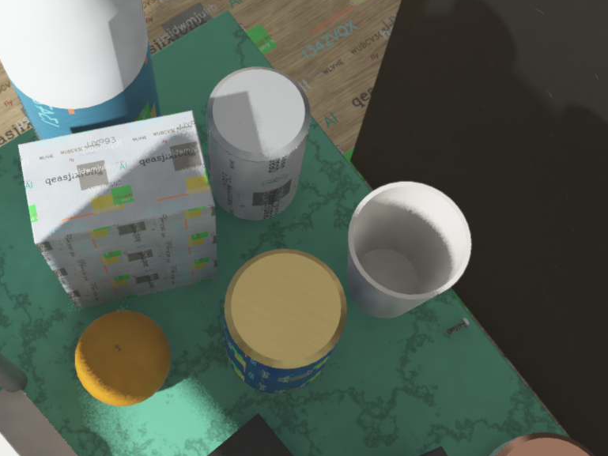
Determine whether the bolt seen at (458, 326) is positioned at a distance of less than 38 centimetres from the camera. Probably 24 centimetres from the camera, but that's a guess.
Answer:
No
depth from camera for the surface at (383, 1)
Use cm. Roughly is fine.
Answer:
153 centimetres
